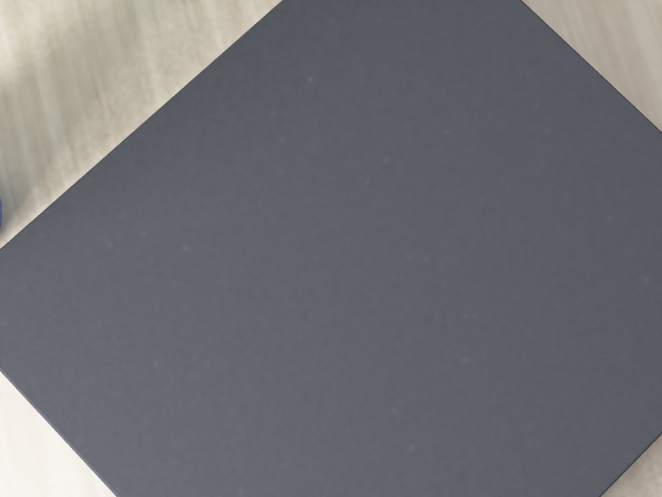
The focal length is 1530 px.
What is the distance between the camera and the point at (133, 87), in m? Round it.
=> 0.57
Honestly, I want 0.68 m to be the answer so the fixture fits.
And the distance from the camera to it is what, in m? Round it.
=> 0.57
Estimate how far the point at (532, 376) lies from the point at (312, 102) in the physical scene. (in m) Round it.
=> 0.12
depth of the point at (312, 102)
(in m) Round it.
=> 0.51
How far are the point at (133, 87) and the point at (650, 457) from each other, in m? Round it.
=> 0.23
